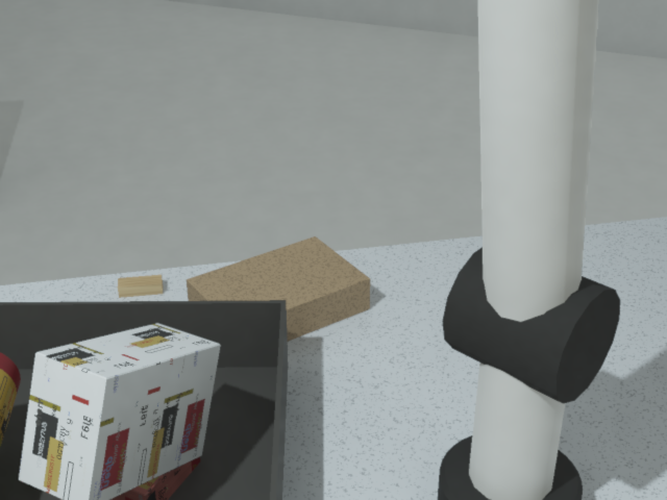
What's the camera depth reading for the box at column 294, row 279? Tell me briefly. Looks like 956 millimeters.
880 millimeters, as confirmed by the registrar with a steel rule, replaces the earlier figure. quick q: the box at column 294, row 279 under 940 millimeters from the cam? Yes.
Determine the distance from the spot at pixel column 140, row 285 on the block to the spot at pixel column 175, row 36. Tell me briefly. 2825 millimeters
